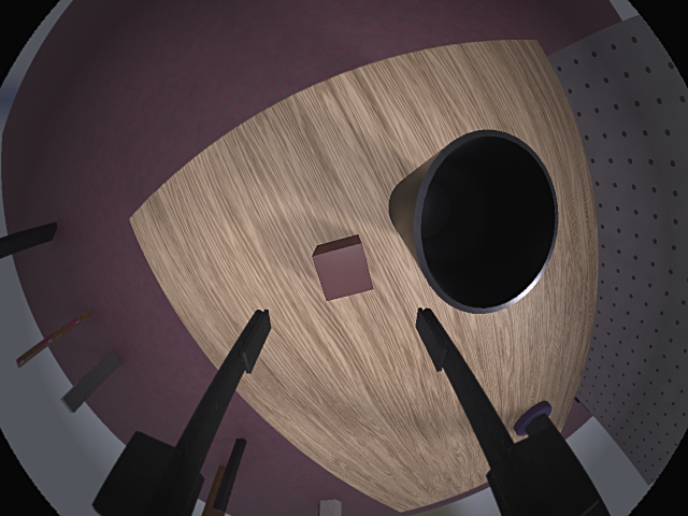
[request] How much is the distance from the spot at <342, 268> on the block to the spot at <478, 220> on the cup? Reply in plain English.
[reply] approx 10.7 cm
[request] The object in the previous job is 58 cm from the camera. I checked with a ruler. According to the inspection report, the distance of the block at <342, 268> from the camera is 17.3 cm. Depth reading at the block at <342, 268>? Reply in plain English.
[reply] The depth is 17.3 cm.
